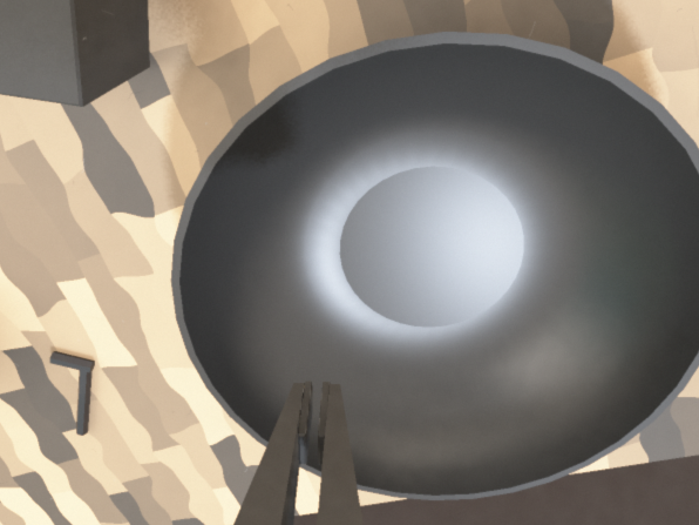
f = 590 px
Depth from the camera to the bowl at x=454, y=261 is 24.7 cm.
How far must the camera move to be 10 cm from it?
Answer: Going by the figure you gave, it's 14.7 cm.
